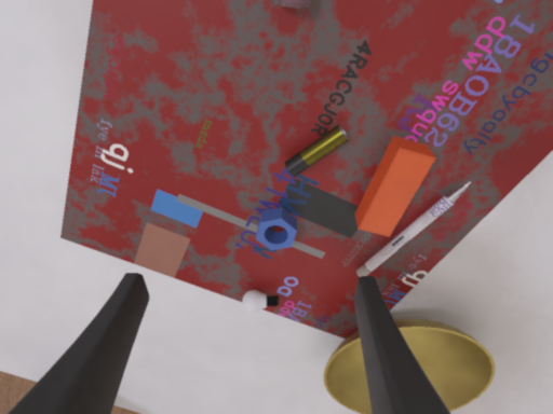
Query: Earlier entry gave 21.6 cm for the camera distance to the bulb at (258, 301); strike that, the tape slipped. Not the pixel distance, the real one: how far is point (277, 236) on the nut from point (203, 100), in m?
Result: 0.132
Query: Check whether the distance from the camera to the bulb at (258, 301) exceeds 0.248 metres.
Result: Yes.
